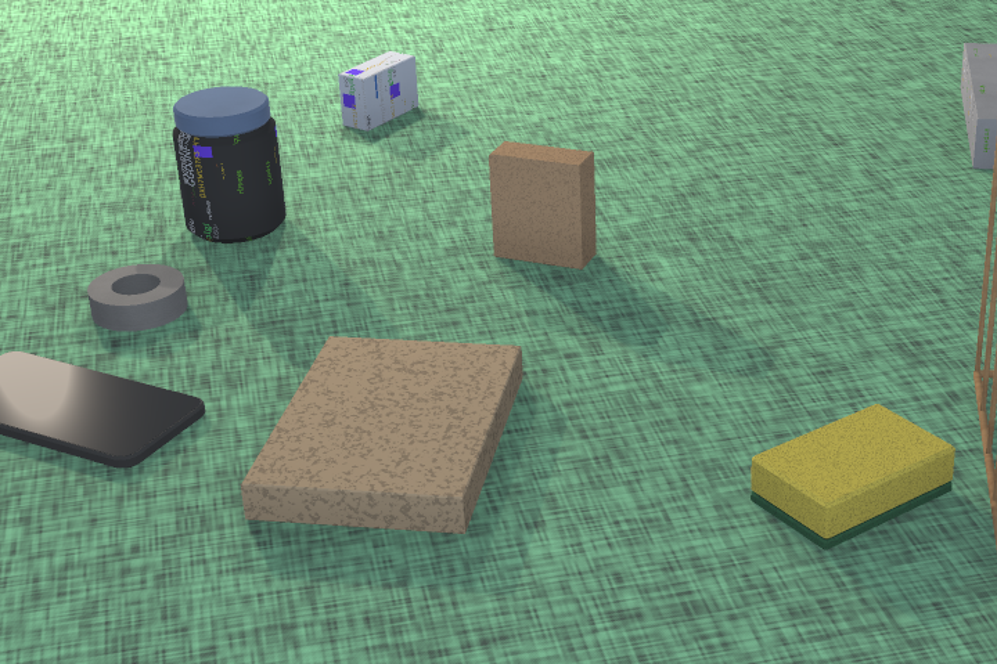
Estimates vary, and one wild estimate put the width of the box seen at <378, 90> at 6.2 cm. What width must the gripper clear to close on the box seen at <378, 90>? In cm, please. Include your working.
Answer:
Depth ≈ 143.9 cm
Endpoints: (366, 63), (391, 118)
Apparent size = √((391 - 366)² + (118 - 63)²) = 60 px
Focal length ≈ 1710 px
Physical size = depth · apparent size / focal length = 143.9 · 60 / 1710 = 5.0 cm
